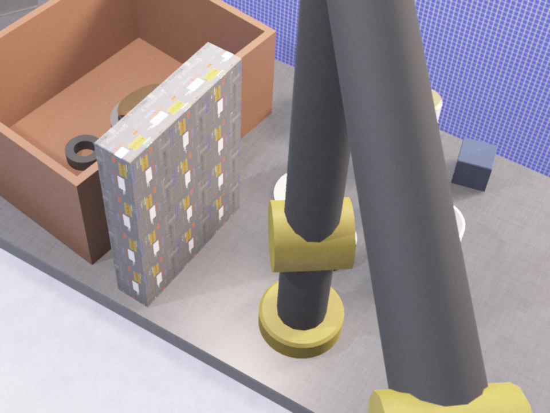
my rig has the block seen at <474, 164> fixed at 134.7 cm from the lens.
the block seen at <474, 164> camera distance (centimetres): 134.7
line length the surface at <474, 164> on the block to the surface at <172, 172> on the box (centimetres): 48.9
